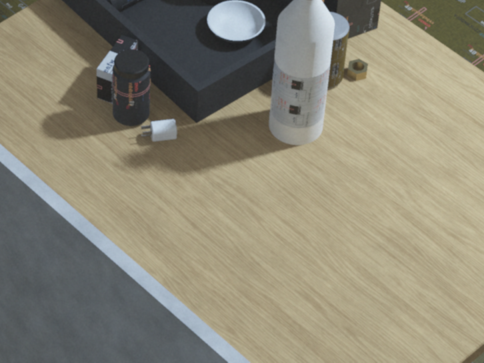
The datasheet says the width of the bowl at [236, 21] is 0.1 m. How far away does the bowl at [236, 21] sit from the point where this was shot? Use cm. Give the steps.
Real size ≈ 10.0 cm (as stated)
Endpoints: (207, 22), (265, 22)
Apparent size = 265 - 207 = 58 px
Focal length ≈ 1850 px
Distance from the camera = focal length × real size / apparent size = 1850 × 10.0 / 58 = 319.0 cm
